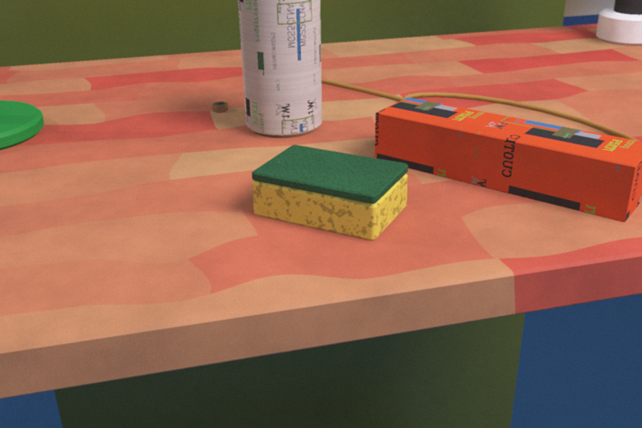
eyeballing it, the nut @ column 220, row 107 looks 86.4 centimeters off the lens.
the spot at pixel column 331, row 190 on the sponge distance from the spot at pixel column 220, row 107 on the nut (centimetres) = 26.5
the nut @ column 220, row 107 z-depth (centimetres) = 66.5
